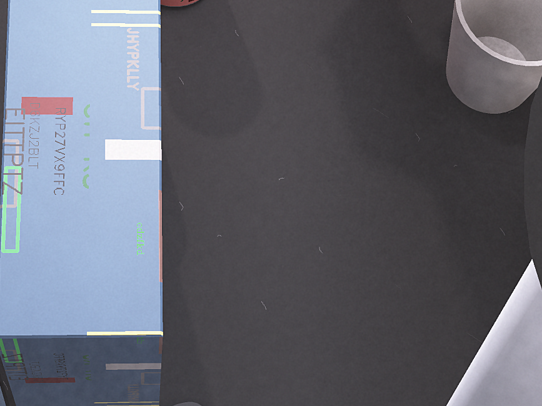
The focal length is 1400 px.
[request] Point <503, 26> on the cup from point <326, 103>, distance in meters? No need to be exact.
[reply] It's about 0.12 meters.
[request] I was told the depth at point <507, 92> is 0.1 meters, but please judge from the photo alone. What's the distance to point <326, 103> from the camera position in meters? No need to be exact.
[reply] Roughly 0.87 meters from the viewpoint.
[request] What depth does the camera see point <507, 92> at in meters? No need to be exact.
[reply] 0.84 meters from the camera.
